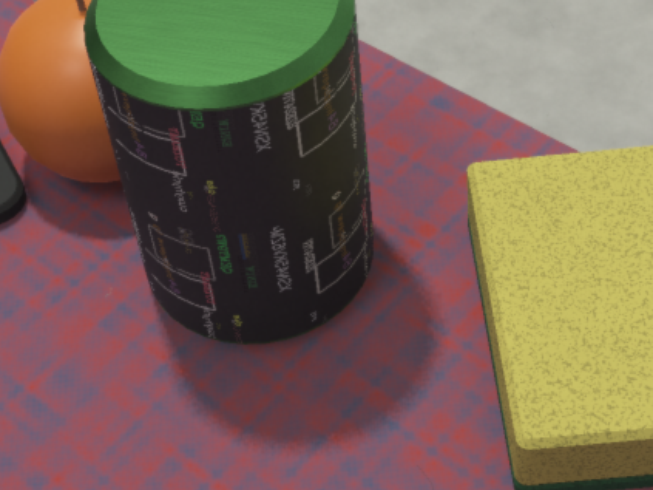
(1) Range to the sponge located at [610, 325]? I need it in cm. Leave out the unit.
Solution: 39.8
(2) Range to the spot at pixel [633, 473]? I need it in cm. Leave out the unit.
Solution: 39
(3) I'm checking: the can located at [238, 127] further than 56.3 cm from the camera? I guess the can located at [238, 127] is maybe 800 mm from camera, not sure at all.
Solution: no
